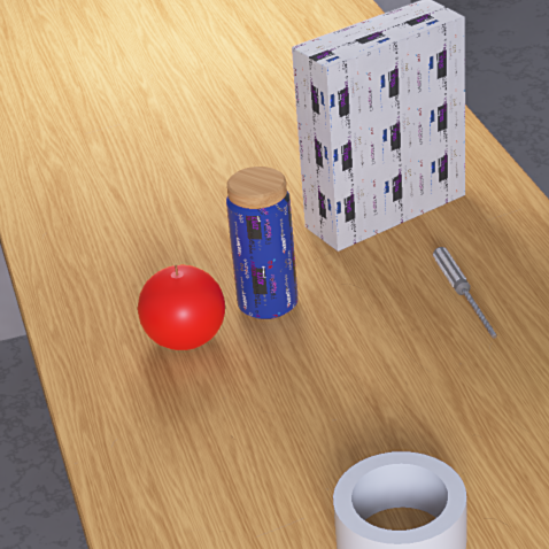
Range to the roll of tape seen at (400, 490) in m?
1.23 meters
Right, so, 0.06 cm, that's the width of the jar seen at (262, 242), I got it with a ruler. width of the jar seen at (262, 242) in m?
That 0.06 cm doesn't fit this picture. I'd estimate 0.06 meters.
